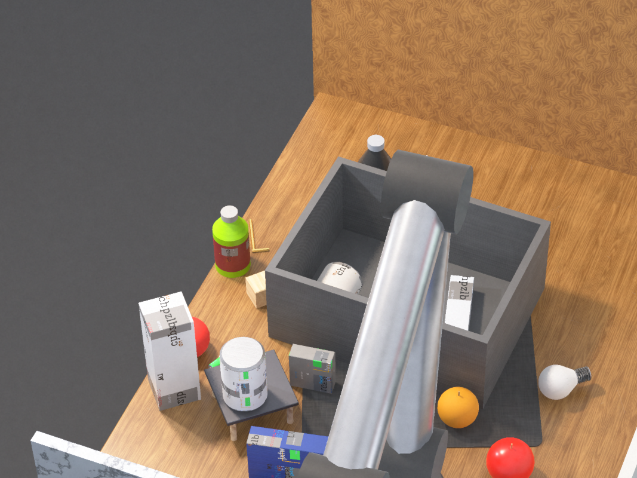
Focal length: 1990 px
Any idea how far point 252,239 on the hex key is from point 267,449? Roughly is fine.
~2 feet.

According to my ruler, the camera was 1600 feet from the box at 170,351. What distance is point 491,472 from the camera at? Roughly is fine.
~11 feet.

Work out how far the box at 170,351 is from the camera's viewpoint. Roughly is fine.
Roughly 11 feet. The 1600 feet figure must have the wrong number or unit.

